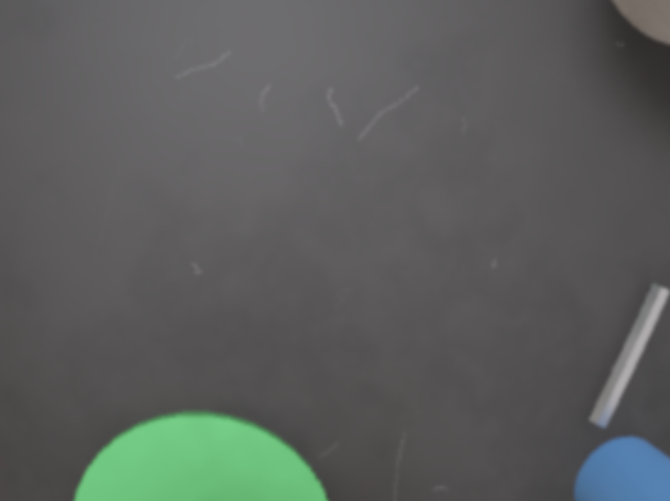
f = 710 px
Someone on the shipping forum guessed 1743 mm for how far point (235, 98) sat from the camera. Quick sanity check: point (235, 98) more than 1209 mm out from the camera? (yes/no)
No.
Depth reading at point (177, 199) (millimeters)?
Roughly 227 mm.
